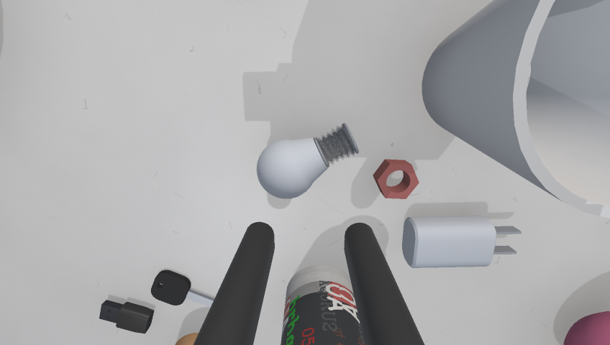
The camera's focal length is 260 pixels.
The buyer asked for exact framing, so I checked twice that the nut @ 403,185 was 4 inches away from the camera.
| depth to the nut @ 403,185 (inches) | 4 |
